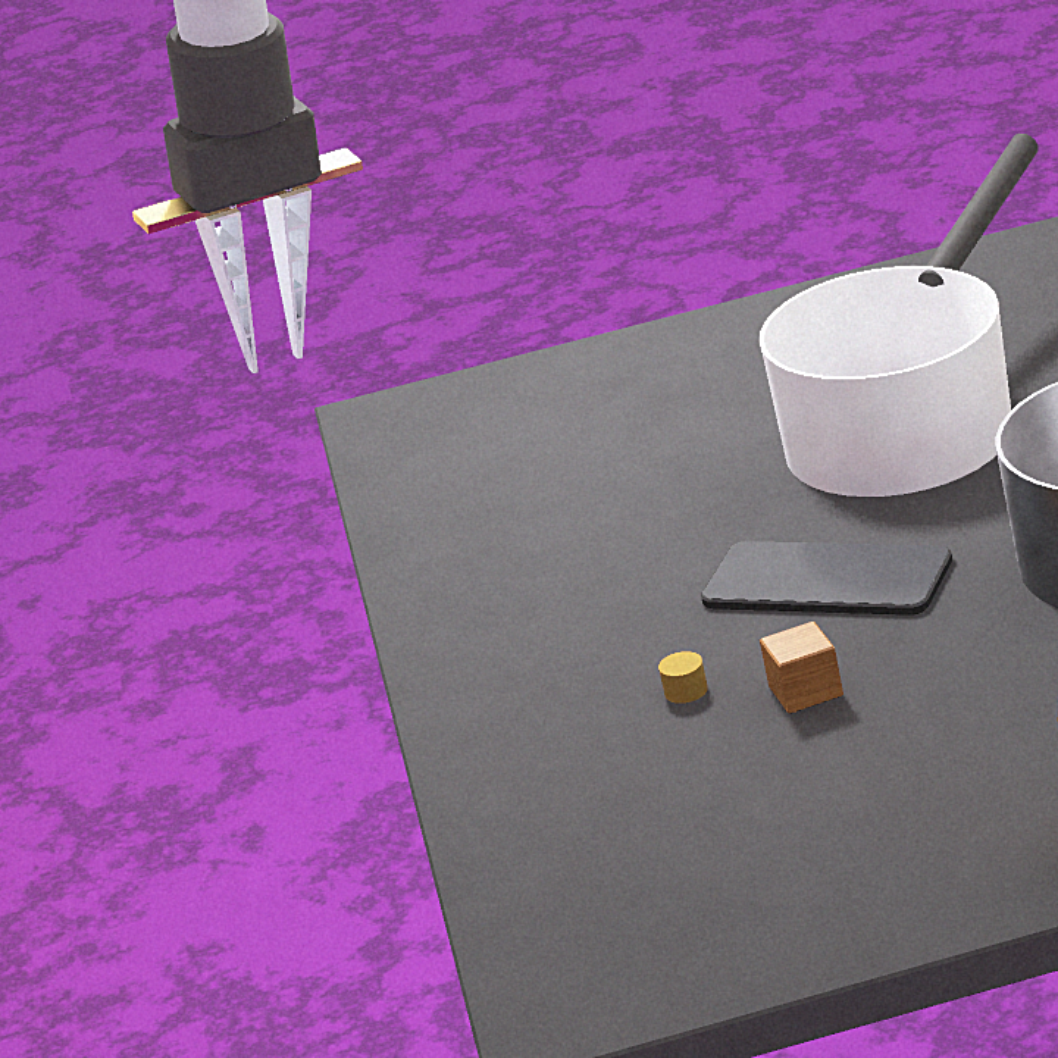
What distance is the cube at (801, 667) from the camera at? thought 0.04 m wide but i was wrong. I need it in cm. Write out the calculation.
True size ~ 4.4 cm
Endpoints: (768, 678), (834, 656)
Size in the image = sqrt((834 - 768)**2 + (678 - 656)**2) = 70 px
Focal length ~ 3350 px
Depth = focal length * true size / size in the image = 3350 * 4.4 / 70 = 210.6 cm
